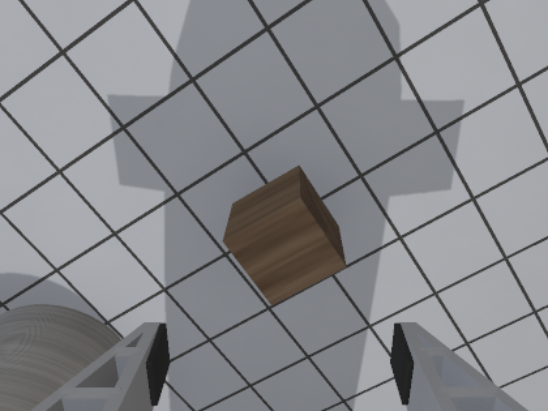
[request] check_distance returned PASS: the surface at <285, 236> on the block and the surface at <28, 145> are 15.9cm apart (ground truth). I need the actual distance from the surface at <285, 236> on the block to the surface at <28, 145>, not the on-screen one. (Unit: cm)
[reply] 15.9cm
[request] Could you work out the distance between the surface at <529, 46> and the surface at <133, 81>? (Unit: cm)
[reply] 21.2cm
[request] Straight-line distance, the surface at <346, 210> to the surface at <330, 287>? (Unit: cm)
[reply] 5.6cm
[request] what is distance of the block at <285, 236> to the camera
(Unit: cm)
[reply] 25.4cm
